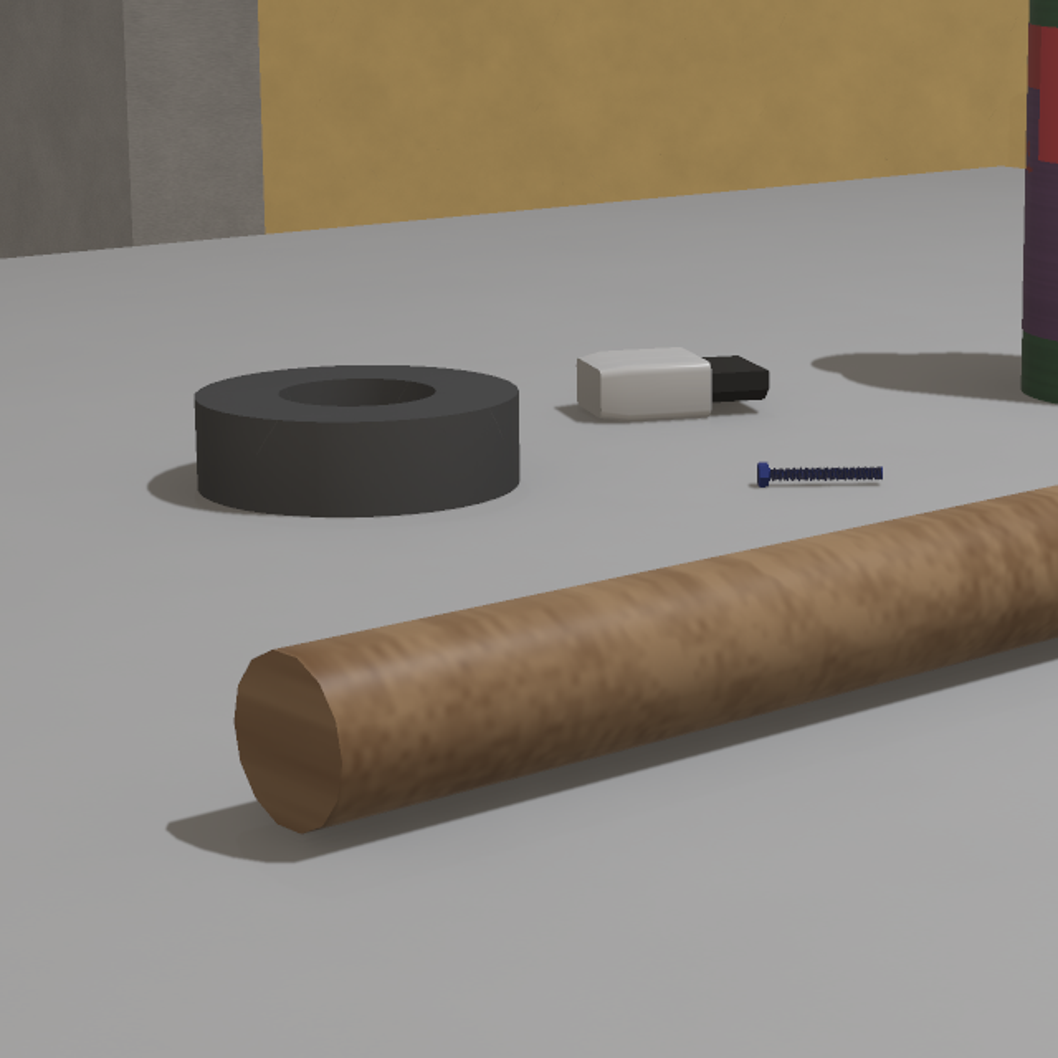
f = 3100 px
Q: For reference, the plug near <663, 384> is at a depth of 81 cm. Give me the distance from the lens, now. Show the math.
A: Depth ~ 81.0 cm (from the question)
Answer: 81.0 cm
